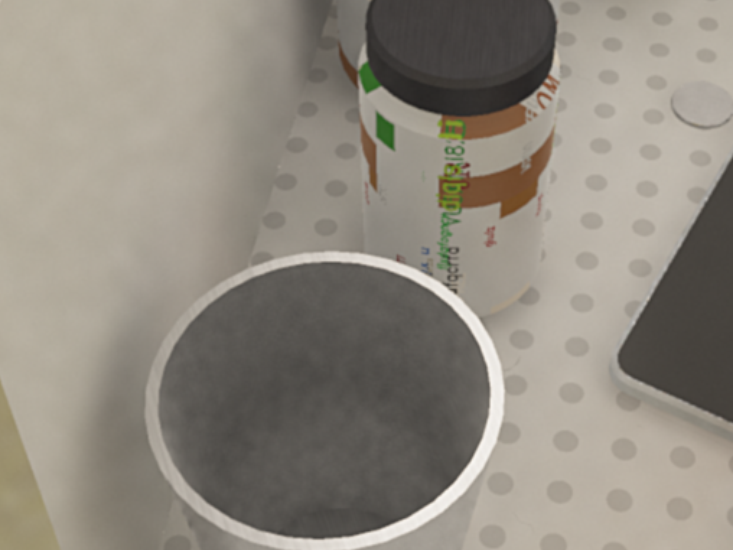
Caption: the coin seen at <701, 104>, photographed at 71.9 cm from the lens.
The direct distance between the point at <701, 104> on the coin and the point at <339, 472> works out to 27.2 cm.
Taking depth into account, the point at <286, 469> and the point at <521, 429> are 10.4 cm apart.
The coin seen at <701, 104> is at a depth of 71.9 cm.
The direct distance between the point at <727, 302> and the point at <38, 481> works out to 31.7 cm.
